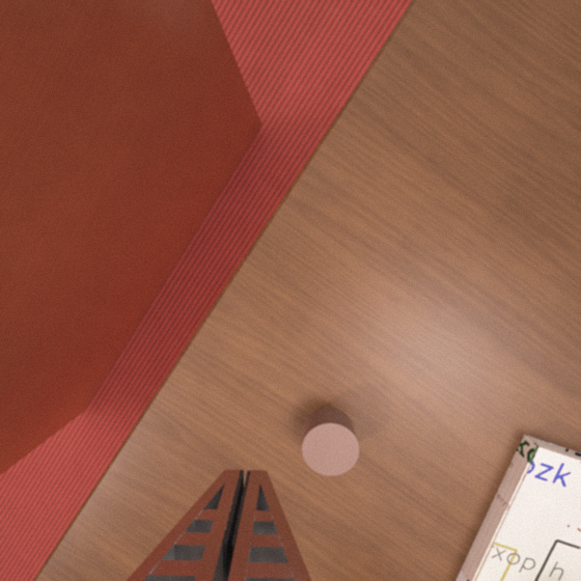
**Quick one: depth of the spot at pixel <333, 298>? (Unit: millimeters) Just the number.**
191

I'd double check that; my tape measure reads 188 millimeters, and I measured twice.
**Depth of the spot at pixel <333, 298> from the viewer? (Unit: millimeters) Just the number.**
188

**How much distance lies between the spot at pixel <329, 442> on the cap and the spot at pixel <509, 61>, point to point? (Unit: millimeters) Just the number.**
210

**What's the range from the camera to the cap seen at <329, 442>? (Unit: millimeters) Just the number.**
182

